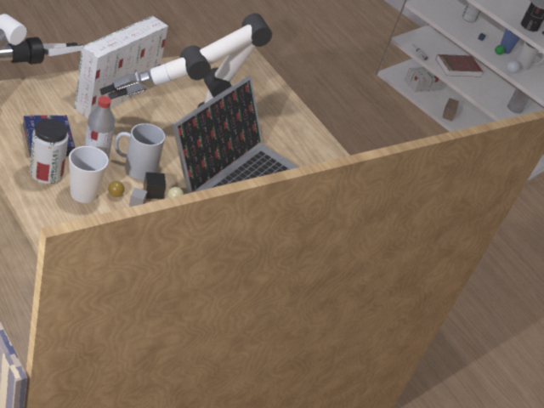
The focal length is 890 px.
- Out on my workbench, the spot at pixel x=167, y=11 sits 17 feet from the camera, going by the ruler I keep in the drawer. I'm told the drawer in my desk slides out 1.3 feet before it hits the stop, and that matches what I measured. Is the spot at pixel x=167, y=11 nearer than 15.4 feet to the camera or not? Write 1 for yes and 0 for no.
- 0
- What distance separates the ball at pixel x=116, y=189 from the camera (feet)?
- 9.2 feet.
